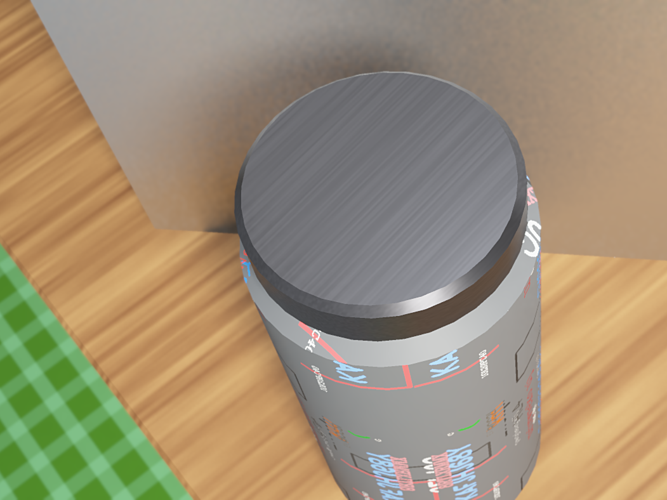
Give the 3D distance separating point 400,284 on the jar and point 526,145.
0.133 meters
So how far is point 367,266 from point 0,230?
About 0.253 meters.
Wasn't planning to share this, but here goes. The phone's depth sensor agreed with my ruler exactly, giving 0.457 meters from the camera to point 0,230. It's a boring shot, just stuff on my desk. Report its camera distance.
Depth: 0.457 meters.
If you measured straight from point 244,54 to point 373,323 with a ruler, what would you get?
It comes to 0.129 meters.
